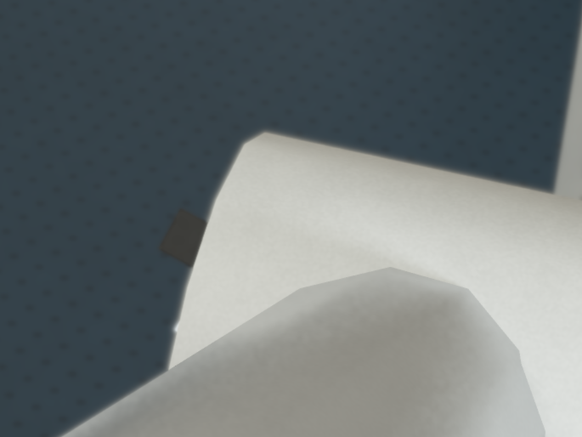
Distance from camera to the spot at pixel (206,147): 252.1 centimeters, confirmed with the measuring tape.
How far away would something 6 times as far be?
1512.6 centimeters
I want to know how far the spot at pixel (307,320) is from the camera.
~42.3 centimeters
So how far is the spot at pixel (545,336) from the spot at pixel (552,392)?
~0.9 centimeters
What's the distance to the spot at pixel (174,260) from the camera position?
~237.8 centimeters
